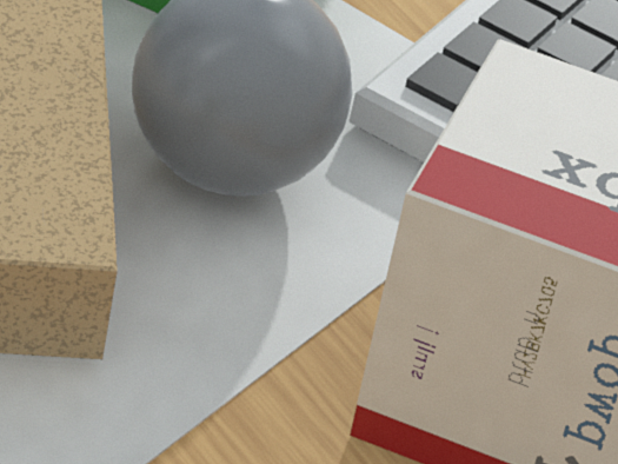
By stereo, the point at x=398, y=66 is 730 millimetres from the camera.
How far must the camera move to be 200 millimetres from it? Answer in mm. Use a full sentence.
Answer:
Going by the figure you gave, it's 530 millimetres.
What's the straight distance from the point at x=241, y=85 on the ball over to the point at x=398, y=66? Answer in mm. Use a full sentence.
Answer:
A string stretched from the point at x=241, y=85 on the ball to the point at x=398, y=66 would measure 66 millimetres.
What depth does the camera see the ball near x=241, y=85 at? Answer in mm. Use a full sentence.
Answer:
The distance between the lens and the ball near x=241, y=85 is 674 millimetres.
